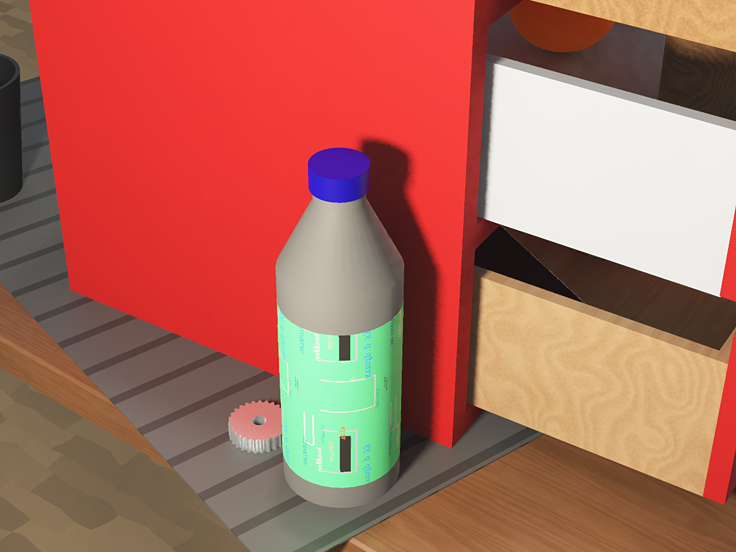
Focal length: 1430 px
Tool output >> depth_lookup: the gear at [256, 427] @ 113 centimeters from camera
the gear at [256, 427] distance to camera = 113 centimeters
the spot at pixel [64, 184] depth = 123 centimeters
